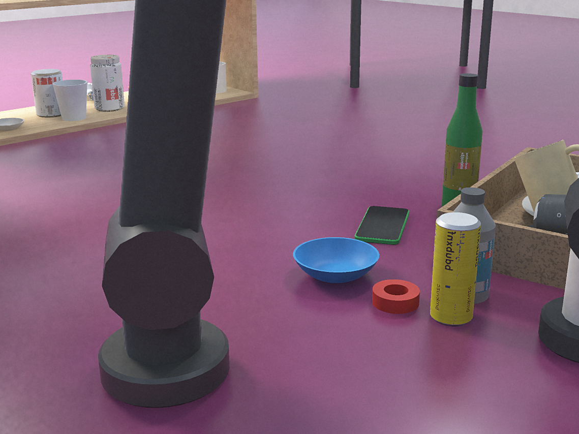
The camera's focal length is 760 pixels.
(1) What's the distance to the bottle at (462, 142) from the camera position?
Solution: 126 cm
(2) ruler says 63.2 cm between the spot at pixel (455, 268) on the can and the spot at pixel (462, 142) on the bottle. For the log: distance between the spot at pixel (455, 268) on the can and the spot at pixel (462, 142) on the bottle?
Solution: 63.2 cm
